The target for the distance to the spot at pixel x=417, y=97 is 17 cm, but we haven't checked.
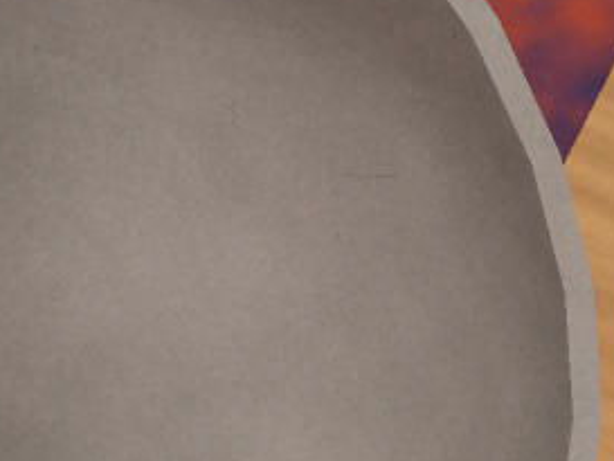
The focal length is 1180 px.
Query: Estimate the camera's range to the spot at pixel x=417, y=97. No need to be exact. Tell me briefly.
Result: The range from the camera to the spot at pixel x=417, y=97 is 15 cm.
